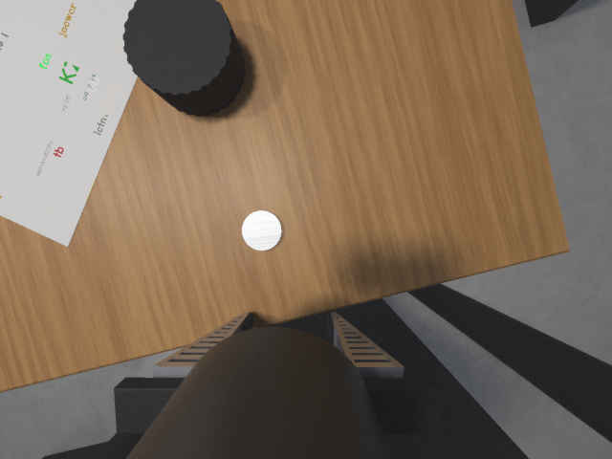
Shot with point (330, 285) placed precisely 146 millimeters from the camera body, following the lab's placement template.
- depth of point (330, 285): 146 millimeters
